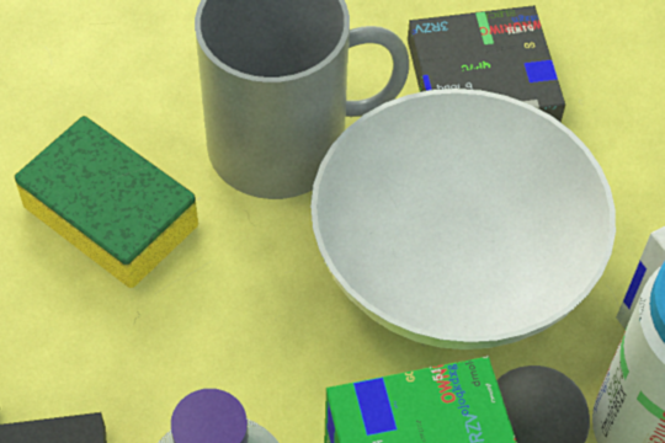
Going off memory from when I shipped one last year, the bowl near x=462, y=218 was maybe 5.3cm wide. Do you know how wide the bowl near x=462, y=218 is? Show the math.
Depth ~ 74.1 cm
Edges: (313, 219), (615, 219)
Size in the image = 615 - 313 = 302 px
Focal length ~ 1350 px
True size = depth * size in the image / focal length = 74.1 * 302 / 1350 = 16.6 cm
